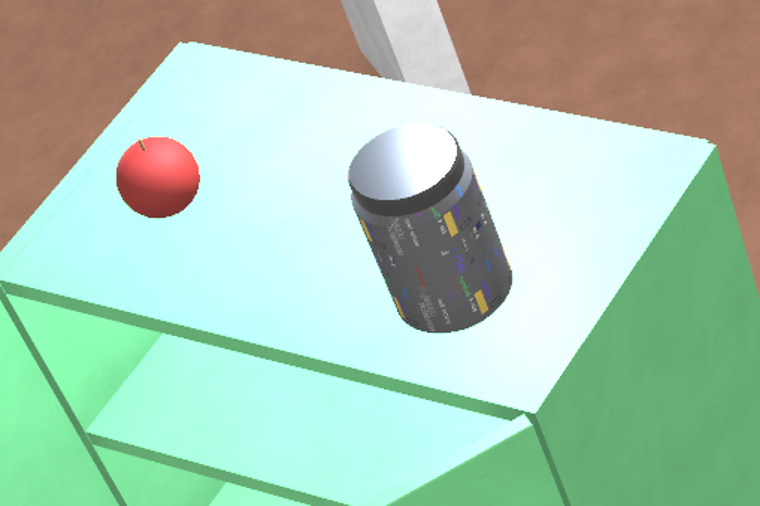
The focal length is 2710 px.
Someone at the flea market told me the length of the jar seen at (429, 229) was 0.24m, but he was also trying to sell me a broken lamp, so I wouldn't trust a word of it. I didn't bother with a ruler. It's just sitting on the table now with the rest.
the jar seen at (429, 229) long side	0.14m
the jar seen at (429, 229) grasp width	0.08m
